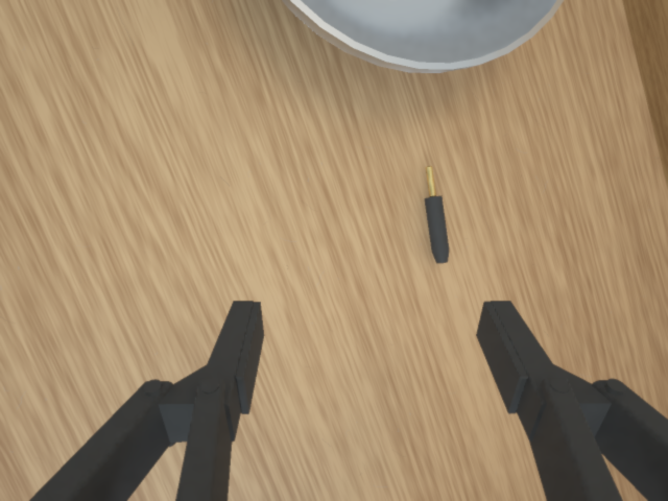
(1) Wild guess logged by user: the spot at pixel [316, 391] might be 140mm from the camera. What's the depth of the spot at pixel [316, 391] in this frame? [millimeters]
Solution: 247
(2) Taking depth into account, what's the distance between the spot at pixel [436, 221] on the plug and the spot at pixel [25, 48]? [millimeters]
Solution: 224
